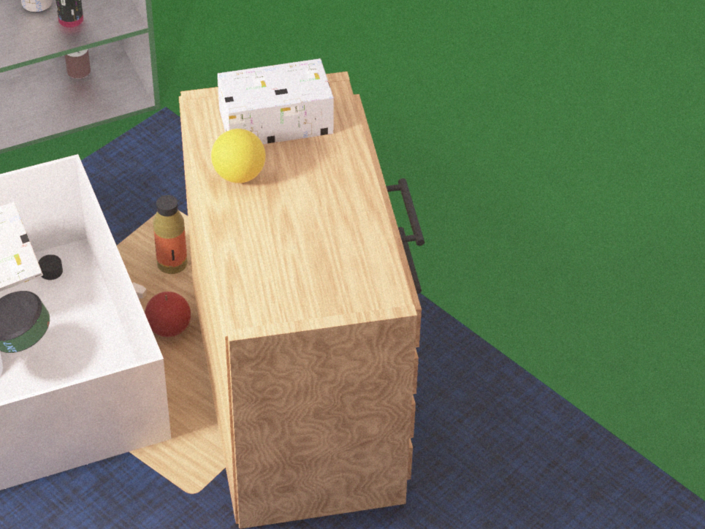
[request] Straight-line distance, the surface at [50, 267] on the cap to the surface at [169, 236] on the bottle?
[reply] approximately 0.18 meters
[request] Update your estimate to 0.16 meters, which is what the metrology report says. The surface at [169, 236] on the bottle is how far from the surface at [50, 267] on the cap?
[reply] 0.16 meters
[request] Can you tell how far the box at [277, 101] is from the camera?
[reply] approximately 1.97 meters
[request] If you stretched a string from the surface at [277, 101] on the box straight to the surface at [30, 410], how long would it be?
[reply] approximately 0.43 meters
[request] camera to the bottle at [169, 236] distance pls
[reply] approximately 2.26 meters
